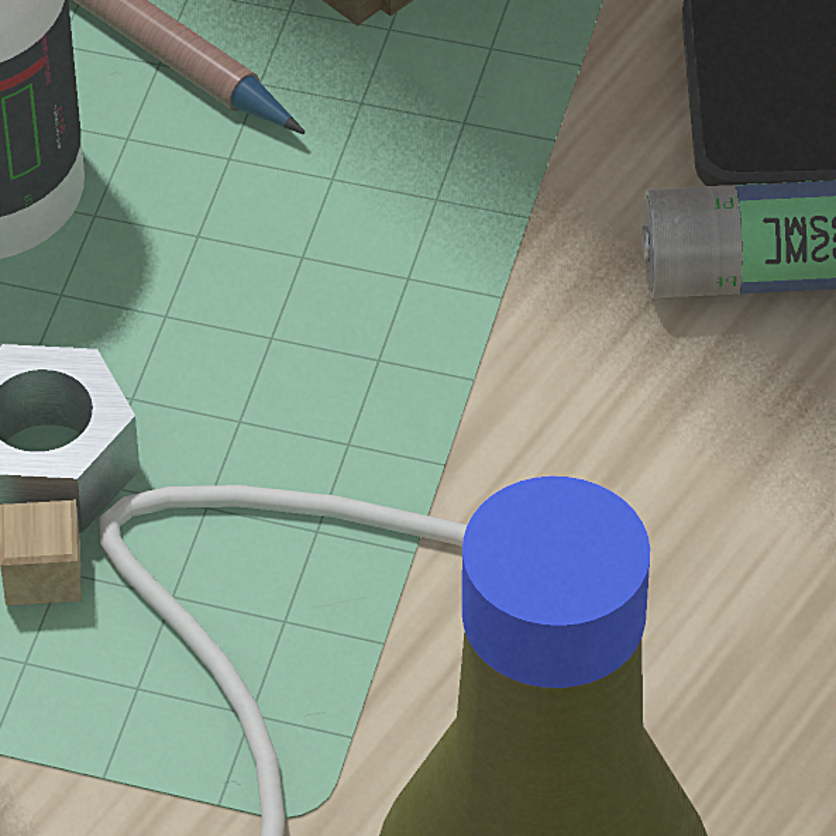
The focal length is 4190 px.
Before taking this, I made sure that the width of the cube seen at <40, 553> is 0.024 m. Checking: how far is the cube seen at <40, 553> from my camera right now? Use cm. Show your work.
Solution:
Actual span = 2.4 cm (your figure)
Endpoints: (0, 554), (79, 551)
Span in pixels = √((79 − 0)² + (554 − 551)²) = 79 px
Distance from the camera = focal length × actual span ÷ span in pixels = 4190 × 2.4 ÷ 79 = 127.3 cm
